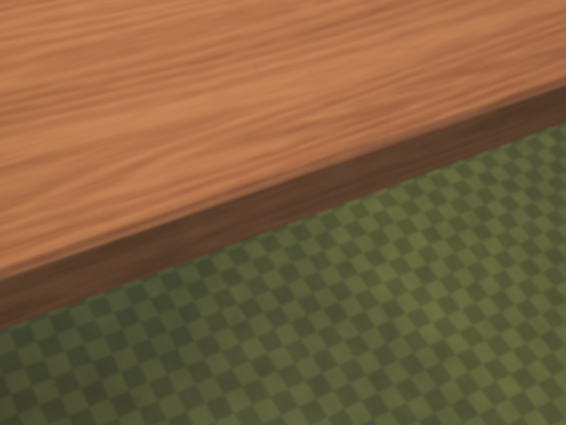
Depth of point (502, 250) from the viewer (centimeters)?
146.8 centimetres
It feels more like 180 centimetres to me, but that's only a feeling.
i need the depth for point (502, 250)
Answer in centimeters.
146.8 centimetres
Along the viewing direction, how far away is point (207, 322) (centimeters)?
122.2 centimetres
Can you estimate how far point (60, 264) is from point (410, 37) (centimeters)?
14.5 centimetres
